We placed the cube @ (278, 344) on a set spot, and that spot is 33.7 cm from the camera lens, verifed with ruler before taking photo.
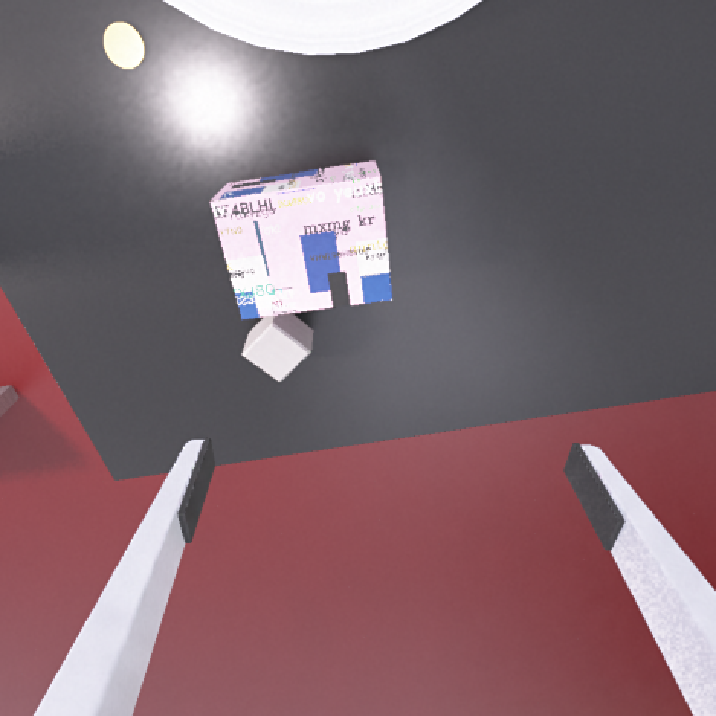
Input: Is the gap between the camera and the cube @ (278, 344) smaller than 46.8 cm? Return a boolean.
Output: true
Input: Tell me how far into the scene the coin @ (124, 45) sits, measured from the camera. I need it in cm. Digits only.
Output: 26.4
